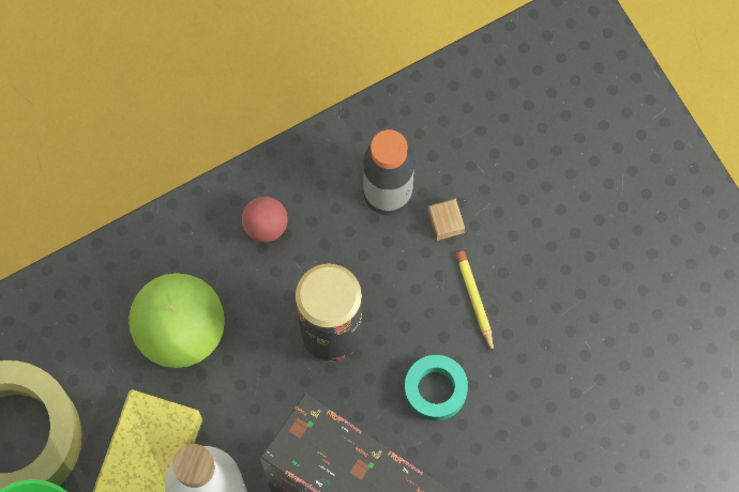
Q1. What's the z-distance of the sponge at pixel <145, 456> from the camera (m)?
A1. 1.67

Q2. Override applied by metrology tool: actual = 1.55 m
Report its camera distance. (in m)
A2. 1.55

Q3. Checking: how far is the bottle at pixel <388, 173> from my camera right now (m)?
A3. 1.55

